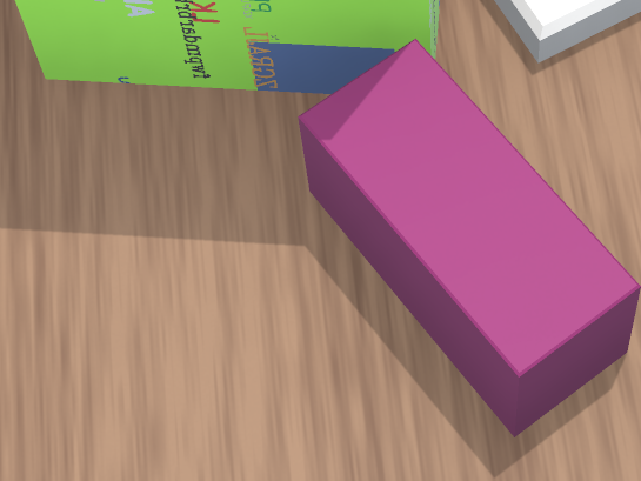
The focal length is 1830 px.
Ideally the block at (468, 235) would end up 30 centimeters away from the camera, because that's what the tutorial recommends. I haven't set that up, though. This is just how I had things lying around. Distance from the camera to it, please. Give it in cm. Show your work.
Physical size: about 8.0 cm
Edges: (347, 85), (590, 378)
Apparent size = sqrt((590 - 347)^2 + (378 - 85)^2) = 381 px
Depth = focal length * physical size / apparent size = 1830 * 8.0 / 381 = 38.4 cm
